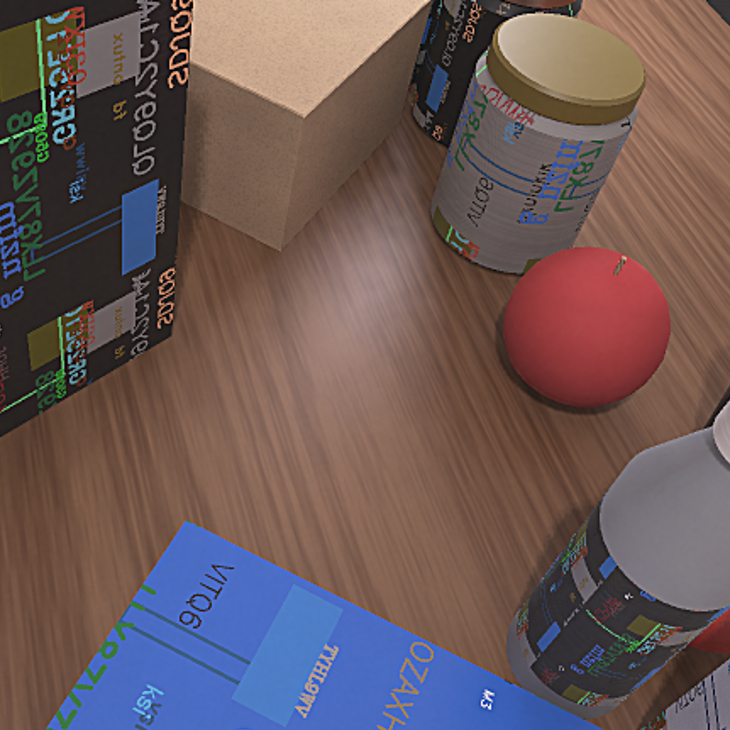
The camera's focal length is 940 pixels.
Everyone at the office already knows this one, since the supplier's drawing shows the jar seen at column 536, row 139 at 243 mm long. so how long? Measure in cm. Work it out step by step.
Real span = 24.3 cm, as given
There's nothing to calculate: the length is 24.3 cm.
